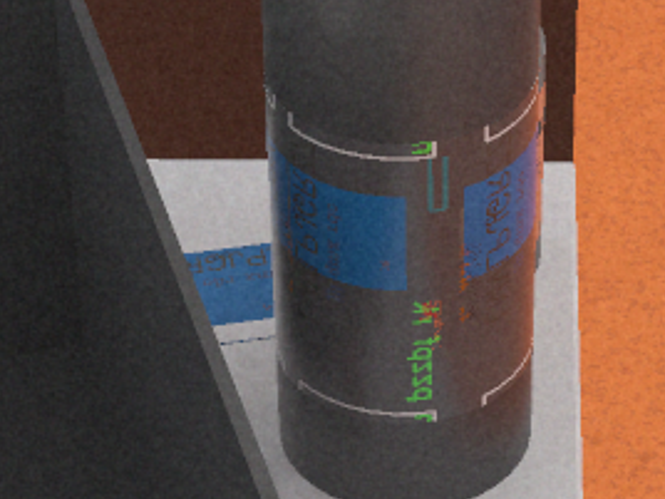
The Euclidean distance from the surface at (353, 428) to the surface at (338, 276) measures 6 cm.
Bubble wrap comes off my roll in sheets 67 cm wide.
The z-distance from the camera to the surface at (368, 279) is 109 cm.
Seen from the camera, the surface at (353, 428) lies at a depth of 113 cm.
